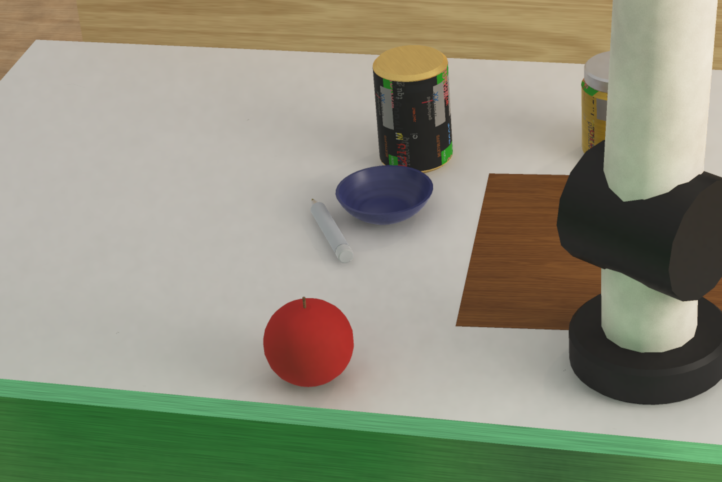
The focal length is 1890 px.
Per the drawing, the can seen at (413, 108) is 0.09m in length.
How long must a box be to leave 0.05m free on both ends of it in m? 0.19
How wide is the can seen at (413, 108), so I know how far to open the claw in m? 0.05
